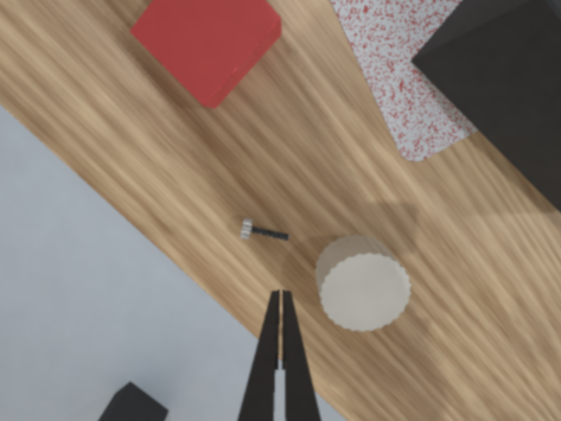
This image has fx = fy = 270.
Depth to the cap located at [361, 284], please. 175 millimetres.
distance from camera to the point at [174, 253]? 203 millimetres.
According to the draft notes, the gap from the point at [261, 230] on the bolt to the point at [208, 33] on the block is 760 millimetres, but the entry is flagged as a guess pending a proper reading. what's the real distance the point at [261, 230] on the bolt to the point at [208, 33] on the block 117 millimetres.
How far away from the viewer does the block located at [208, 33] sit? 137 millimetres.
